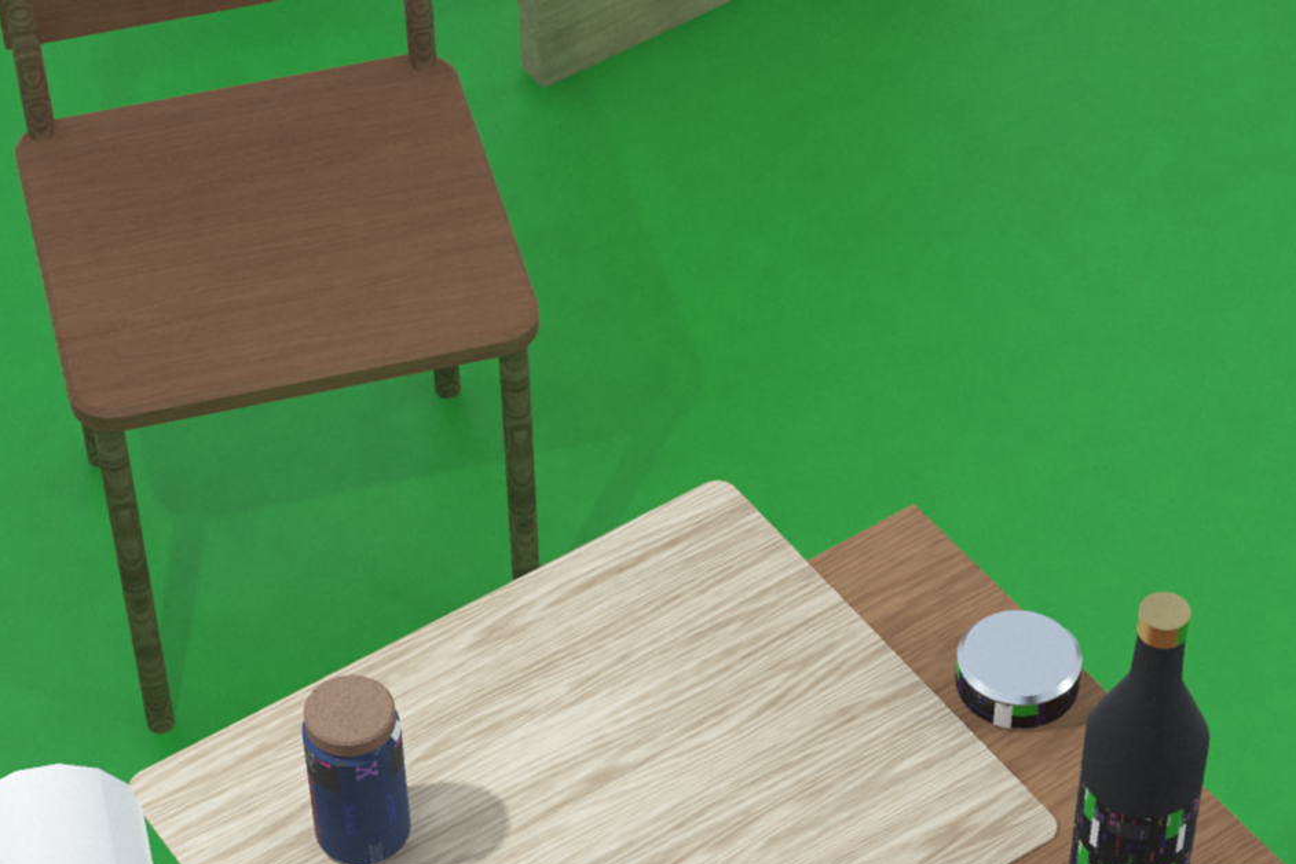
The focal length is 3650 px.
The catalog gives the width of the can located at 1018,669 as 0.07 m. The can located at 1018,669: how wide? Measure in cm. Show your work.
Actual size ~ 7.0 cm (from the question)
Answer: 7.0 cm
